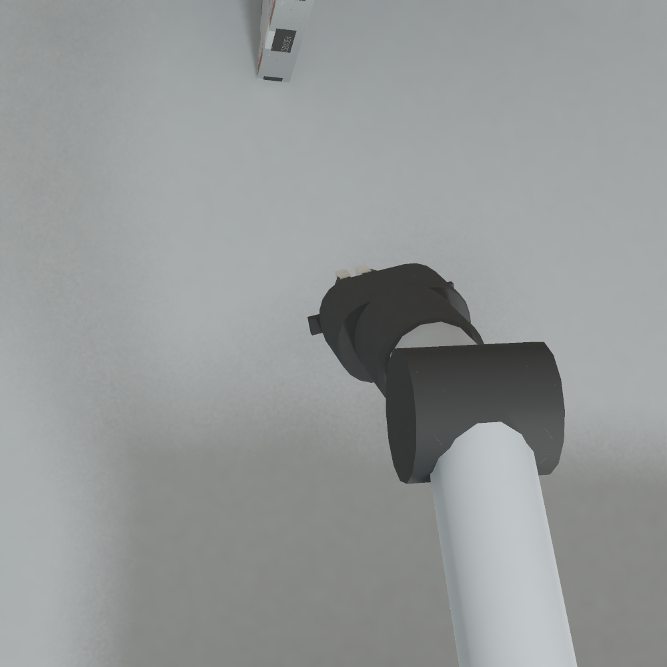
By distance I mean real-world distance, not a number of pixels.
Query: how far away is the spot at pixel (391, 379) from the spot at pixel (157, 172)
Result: ~148 cm
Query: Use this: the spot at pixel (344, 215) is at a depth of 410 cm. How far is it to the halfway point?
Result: 205 cm
